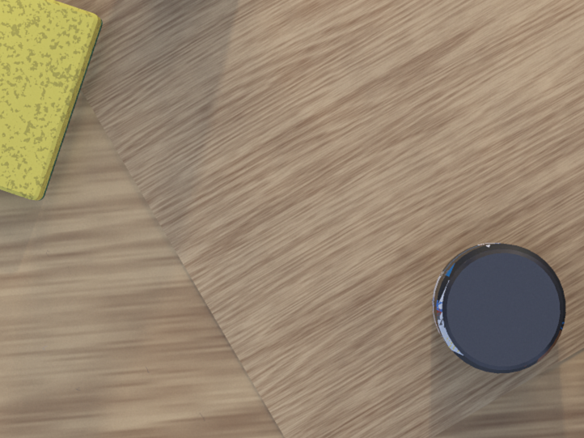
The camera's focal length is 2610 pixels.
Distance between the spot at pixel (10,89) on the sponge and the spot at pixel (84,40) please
0.05 metres
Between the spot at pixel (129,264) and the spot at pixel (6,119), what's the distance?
0.11 metres
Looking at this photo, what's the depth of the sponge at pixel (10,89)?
1.43 metres
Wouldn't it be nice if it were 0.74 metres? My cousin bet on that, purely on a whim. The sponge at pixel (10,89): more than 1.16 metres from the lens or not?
Yes
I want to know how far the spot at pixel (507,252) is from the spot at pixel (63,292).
0.26 metres
